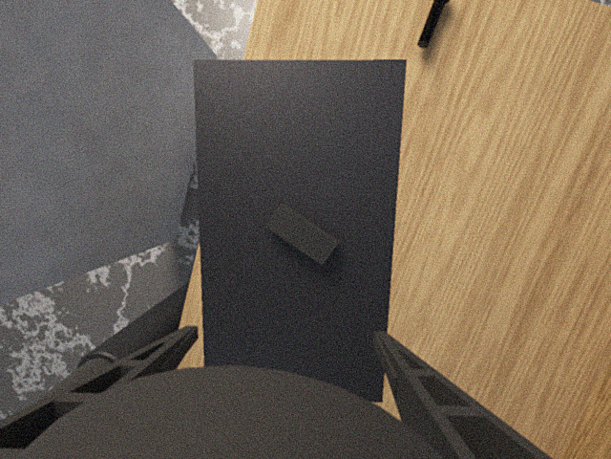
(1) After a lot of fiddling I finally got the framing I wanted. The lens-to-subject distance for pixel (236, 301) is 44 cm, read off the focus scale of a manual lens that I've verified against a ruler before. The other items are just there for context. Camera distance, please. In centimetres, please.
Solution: 44 cm
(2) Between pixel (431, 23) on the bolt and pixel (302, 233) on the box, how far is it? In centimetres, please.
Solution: 30.5 cm
